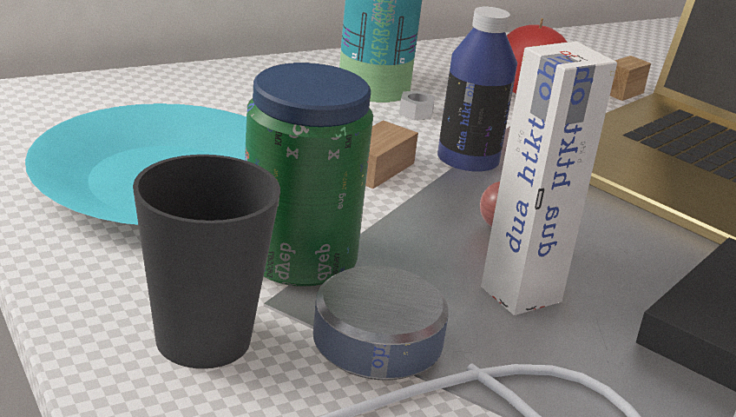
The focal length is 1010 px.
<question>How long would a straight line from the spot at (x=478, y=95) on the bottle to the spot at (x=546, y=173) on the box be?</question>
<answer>approx 8.9 inches</answer>
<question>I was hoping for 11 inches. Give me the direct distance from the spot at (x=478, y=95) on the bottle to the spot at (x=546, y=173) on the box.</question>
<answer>Somewhere around 8.9 inches.</answer>
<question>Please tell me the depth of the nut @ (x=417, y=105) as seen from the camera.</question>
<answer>About 38.6 inches.</answer>
